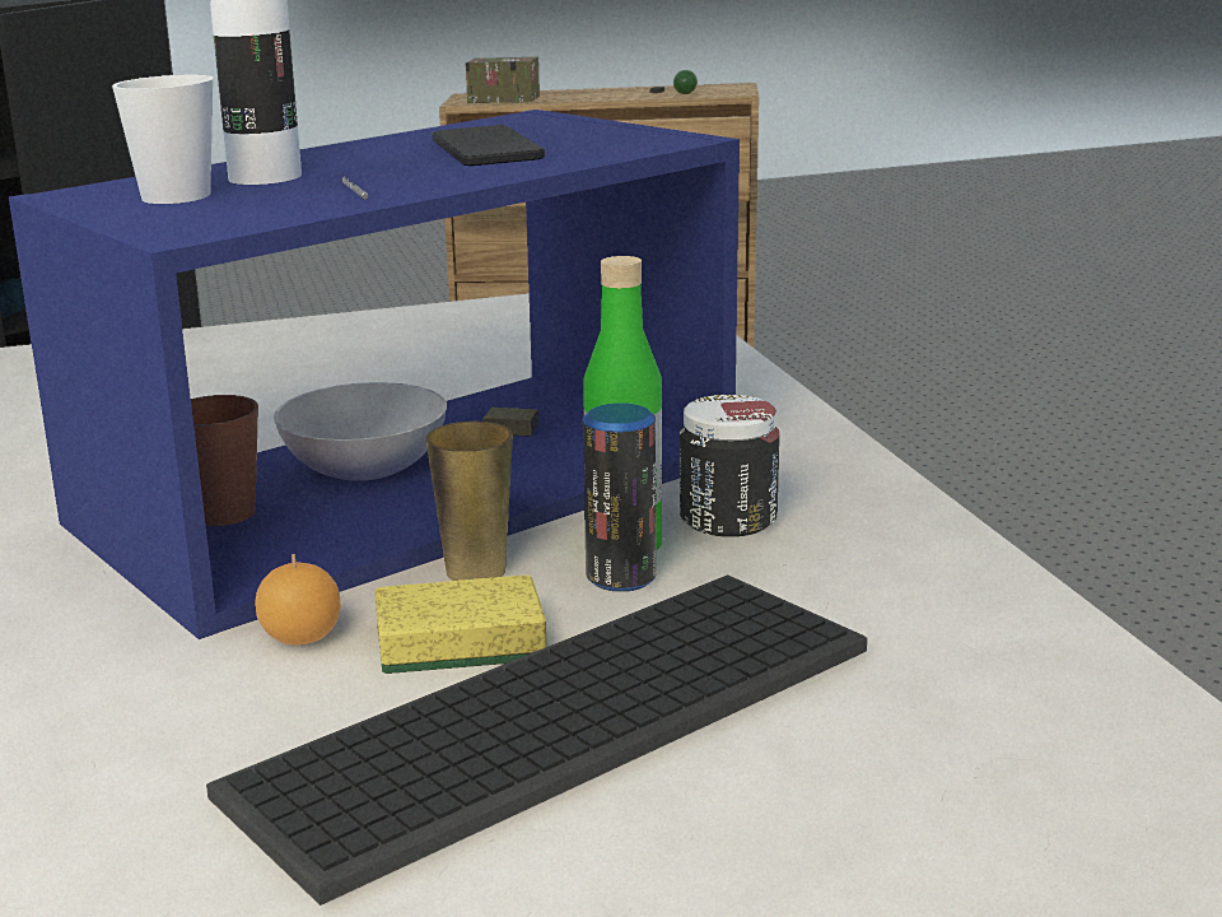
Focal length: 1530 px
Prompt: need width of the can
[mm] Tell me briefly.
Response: Close to 51 millimetres.

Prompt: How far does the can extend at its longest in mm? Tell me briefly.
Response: Looks like 140 millimetres.

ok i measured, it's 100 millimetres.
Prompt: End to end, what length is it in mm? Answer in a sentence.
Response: That's given as 100 millimetres.

